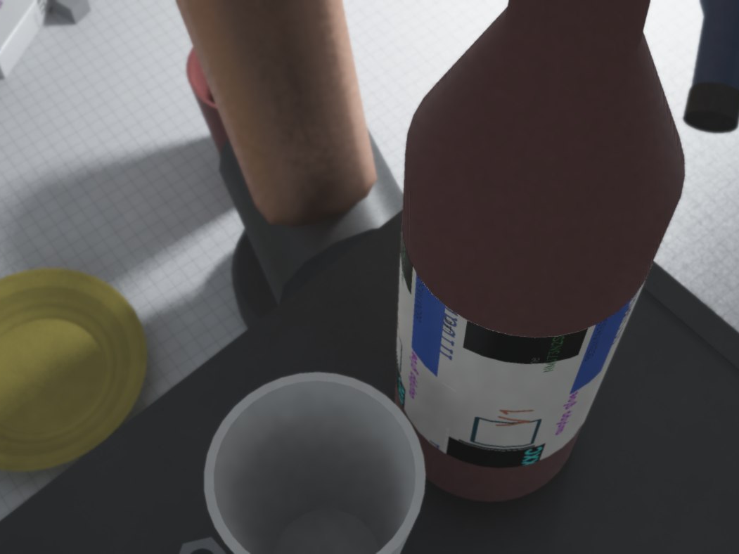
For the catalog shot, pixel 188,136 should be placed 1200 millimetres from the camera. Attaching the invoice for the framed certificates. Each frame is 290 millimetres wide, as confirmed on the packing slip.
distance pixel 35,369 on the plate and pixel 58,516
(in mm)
384 millimetres
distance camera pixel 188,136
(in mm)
922 millimetres
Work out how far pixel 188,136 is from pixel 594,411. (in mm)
537 millimetres
